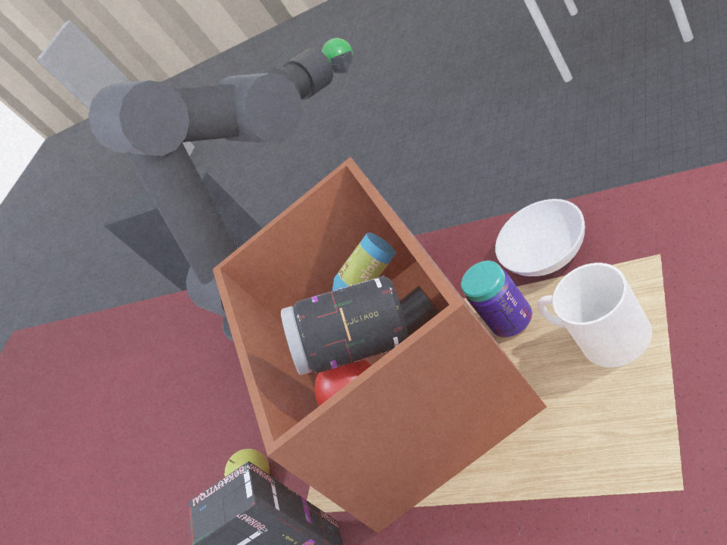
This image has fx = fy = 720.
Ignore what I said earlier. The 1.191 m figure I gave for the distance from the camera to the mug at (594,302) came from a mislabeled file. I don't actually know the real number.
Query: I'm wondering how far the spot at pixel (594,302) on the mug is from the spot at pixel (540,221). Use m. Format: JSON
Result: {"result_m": 0.19}
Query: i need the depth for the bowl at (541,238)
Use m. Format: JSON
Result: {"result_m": 1.038}
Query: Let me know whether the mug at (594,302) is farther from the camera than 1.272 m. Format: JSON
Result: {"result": false}
